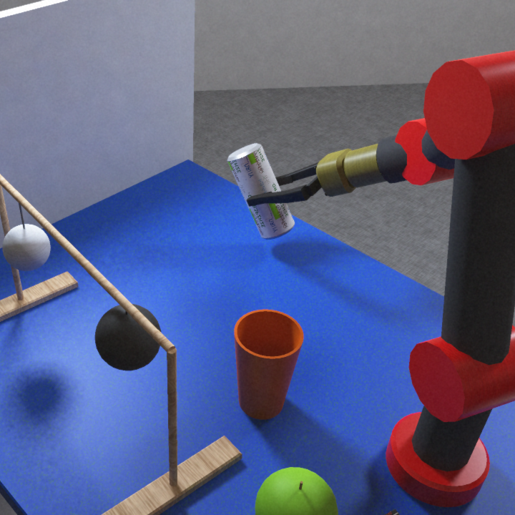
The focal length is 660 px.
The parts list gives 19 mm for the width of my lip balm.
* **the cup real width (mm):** 64
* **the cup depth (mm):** 688
